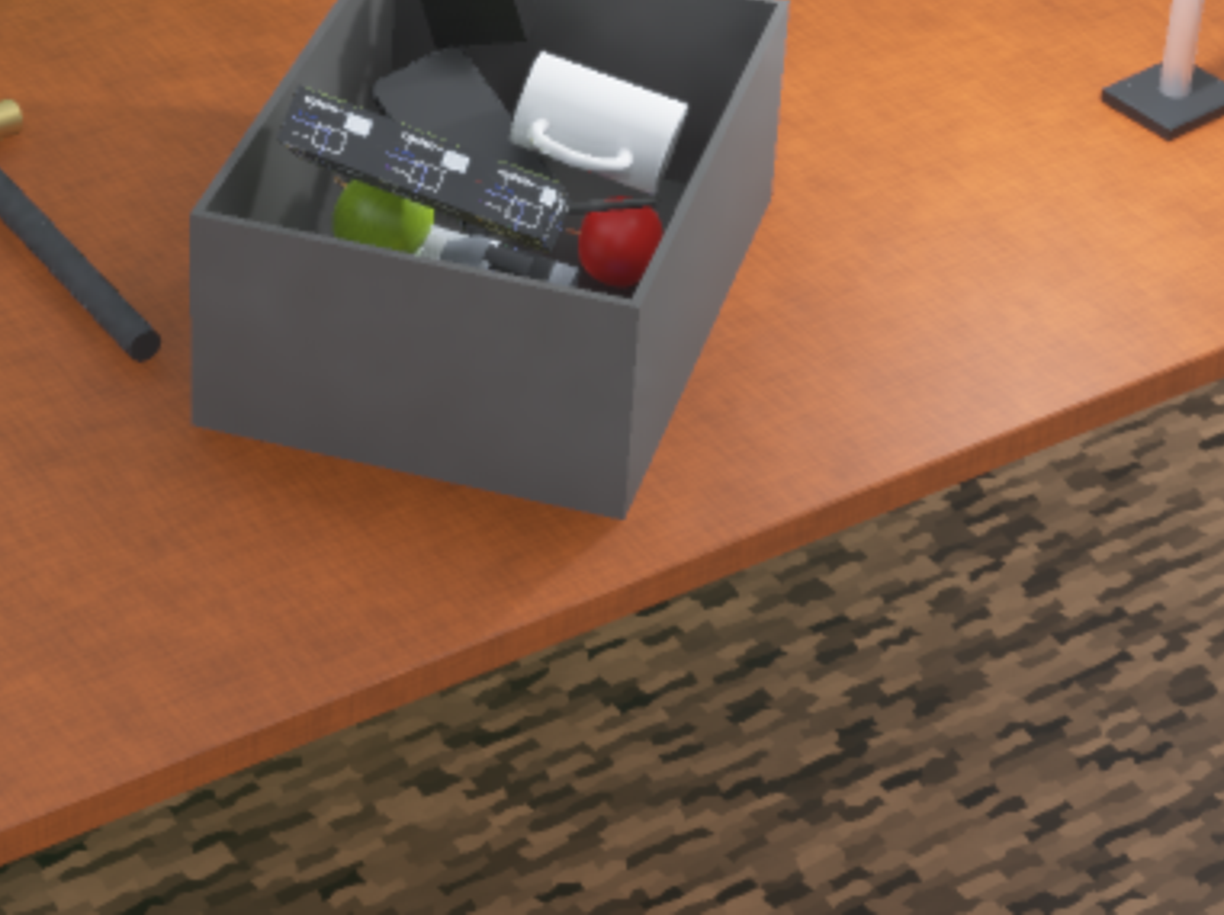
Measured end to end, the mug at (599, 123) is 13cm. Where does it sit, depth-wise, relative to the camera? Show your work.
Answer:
Actual span = 13.0 cm (given)
Edges: (524, 96), (669, 150)
Span in pixels = √((669 − 524)² + (150 − 96)²) = 155 px
Focal length ≈ 3840 px
Depth = focal length × actual span / span in pixels = 3840 × 13.0 / 155 = 322.1 cm
